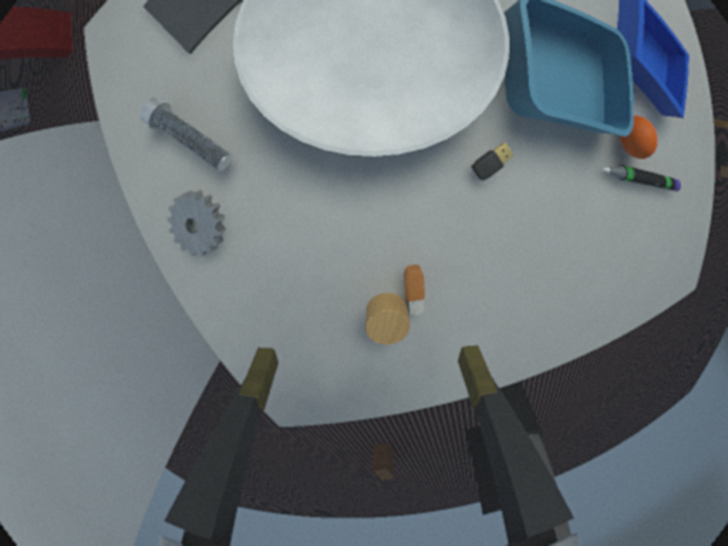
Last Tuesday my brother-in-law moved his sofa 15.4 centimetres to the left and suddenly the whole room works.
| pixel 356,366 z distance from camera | 27.5 centimetres |
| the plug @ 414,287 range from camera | 21.3 centimetres |
